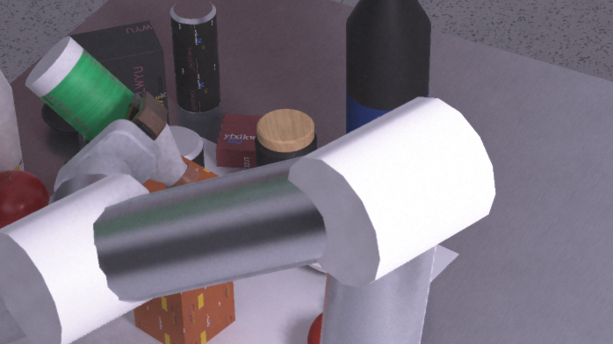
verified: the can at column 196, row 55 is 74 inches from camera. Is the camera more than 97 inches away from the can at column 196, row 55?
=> No.
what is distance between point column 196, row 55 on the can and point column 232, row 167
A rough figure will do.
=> About 5 inches.
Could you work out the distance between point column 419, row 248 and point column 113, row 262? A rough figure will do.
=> About 9 inches.
